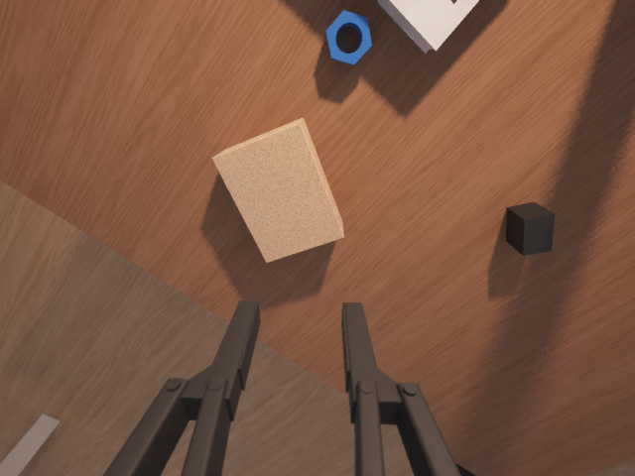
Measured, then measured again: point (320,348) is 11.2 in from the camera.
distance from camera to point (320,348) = 11.2 in
